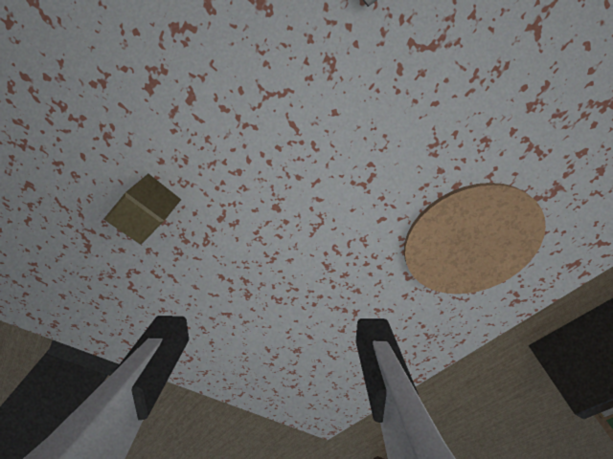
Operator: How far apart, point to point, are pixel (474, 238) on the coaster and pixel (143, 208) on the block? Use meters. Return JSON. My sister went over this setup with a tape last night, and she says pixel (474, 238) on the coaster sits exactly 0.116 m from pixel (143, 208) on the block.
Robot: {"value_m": 0.116}
